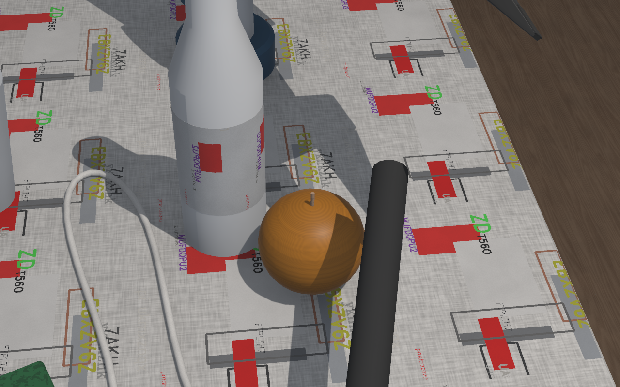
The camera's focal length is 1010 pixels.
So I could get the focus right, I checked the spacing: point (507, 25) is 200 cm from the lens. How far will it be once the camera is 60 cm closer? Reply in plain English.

That would be 140 cm.

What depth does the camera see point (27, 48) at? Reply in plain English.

74 cm from the camera.

